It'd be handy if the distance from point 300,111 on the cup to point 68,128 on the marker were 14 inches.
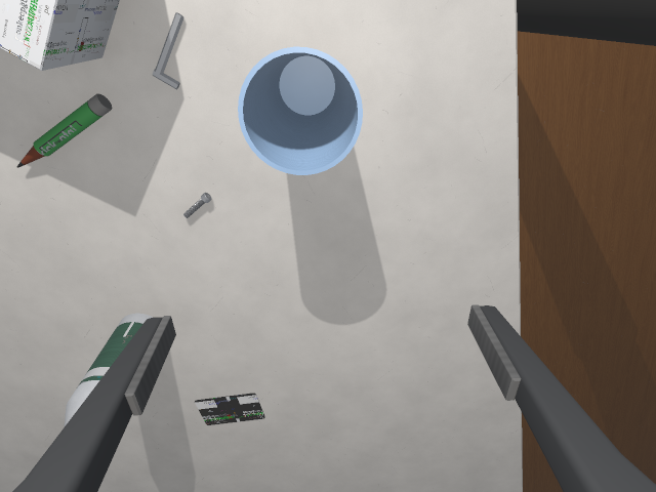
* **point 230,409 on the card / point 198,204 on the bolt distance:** 12.3 inches
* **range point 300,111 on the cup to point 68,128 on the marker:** 7.8 inches
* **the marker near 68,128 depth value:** 13.3 inches
